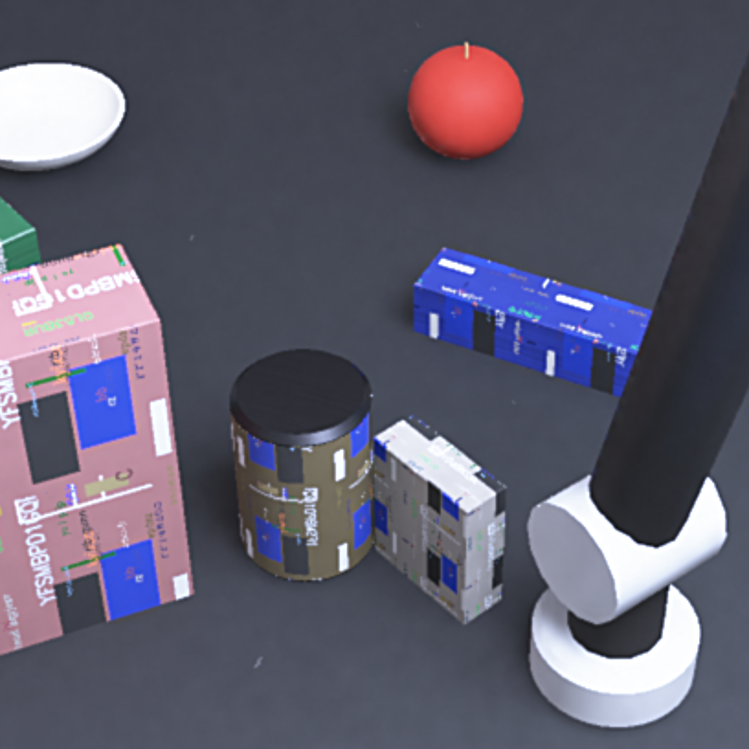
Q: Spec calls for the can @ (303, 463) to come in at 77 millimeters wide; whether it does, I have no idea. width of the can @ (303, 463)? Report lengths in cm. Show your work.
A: Depth ≈ 97.5 cm
Endpoints: (235, 467), (373, 463)
Size in the image = √((373 − 235)² + (467 − 463)²) = 138 px
Focal length ≈ 1870 px
Physical size = depth × size in the image ÷ focal length = 97.5 × 138 ÷ 1870 = 7.2 cm
